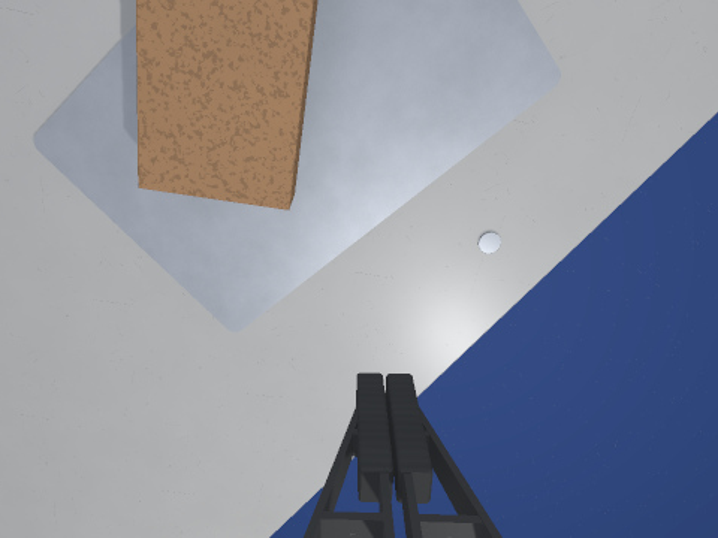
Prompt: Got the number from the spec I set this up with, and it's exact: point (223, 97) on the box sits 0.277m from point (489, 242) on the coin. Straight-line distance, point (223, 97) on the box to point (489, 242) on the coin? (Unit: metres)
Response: 0.277

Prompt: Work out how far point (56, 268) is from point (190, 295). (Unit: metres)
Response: 0.136

